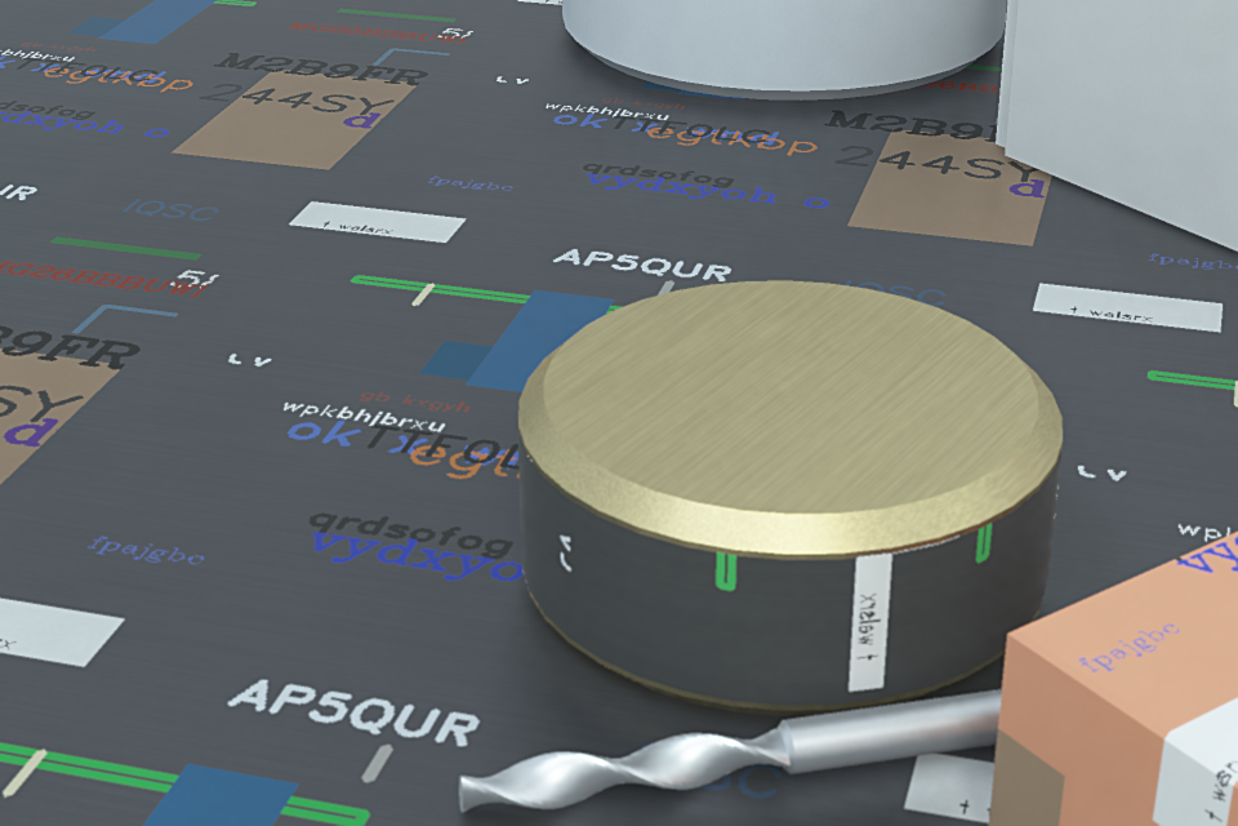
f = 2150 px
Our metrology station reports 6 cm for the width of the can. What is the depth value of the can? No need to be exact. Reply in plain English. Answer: The depth is 23 cm.
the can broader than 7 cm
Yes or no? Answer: No.
